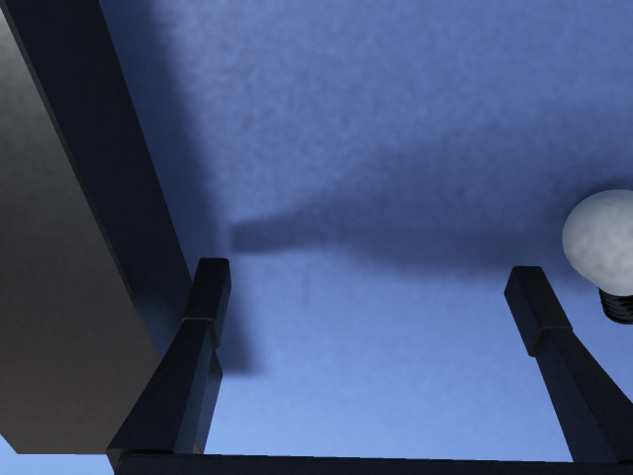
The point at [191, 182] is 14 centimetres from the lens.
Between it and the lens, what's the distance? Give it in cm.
14 centimetres.
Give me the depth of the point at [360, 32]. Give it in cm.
11.3 centimetres.
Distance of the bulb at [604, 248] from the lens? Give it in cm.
11.9 centimetres.
